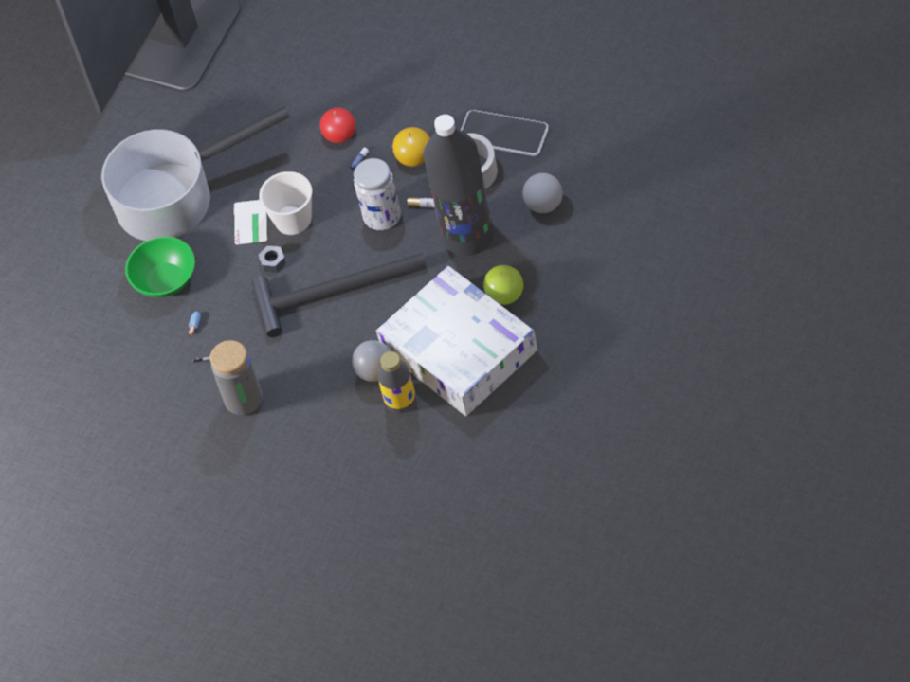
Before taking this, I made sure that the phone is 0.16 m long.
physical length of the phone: 0.16 m
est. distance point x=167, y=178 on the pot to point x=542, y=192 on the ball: 0.74 m
